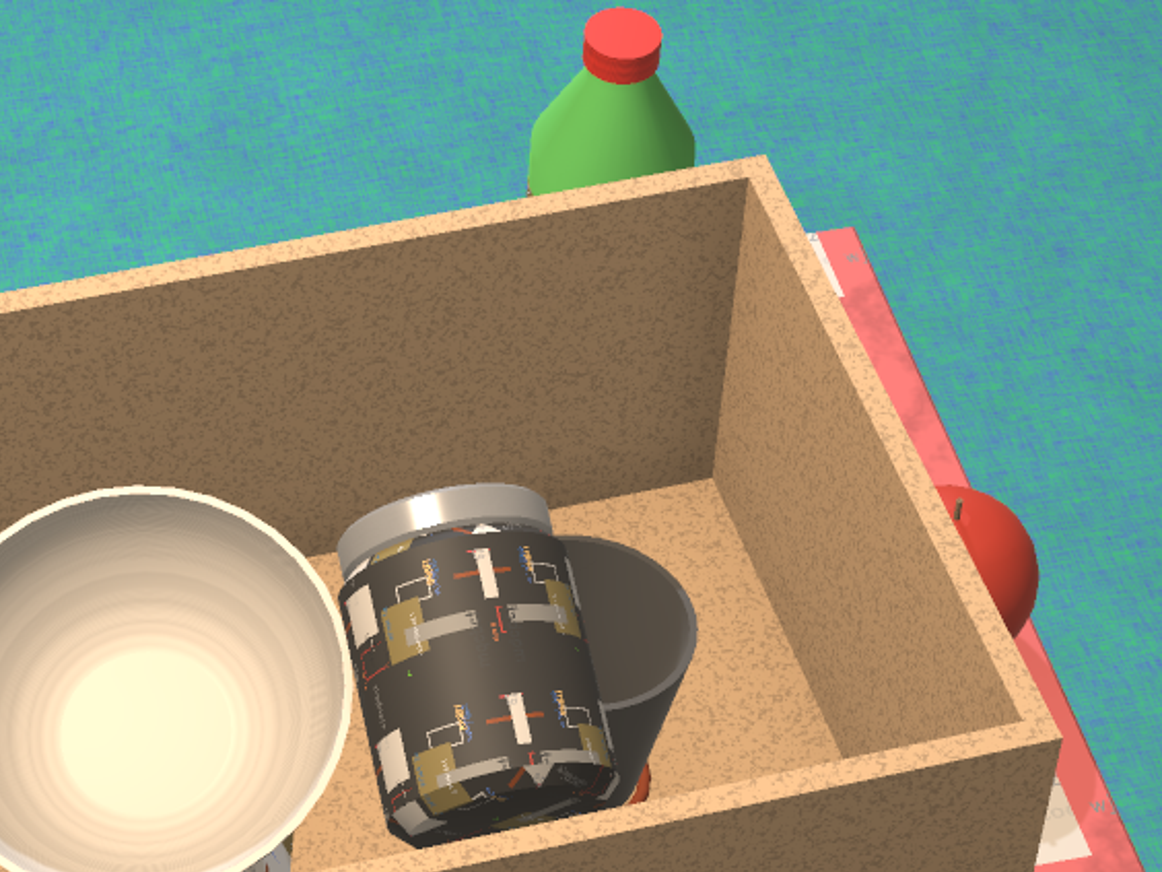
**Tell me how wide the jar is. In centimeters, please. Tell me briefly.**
Looks like 8 cm.

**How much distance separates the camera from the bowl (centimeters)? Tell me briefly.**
162 cm or so.

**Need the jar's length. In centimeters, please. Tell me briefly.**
Looks like 12 cm.

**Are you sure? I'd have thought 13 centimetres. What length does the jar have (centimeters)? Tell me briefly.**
Around 12 cm, longest side.

